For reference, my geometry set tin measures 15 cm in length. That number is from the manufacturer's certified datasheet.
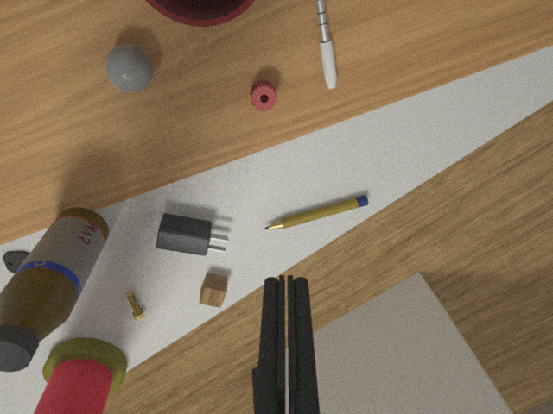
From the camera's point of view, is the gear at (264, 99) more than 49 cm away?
No.

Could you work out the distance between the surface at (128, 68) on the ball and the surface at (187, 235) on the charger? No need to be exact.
Around 15 cm.

